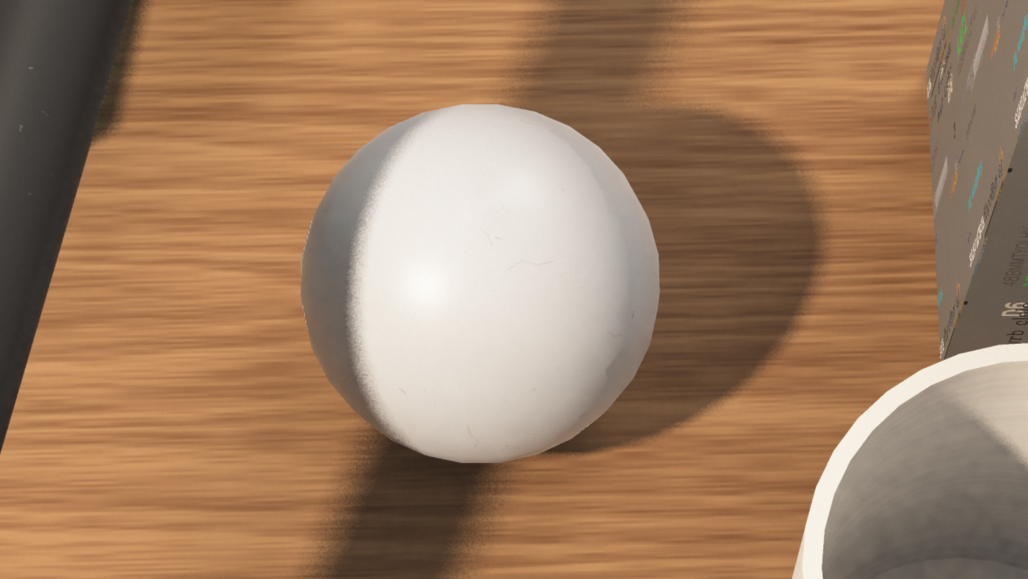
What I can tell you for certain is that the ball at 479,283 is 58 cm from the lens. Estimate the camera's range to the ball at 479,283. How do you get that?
Depth = 58.0 cm, as given
So the depth is 58.0 cm.
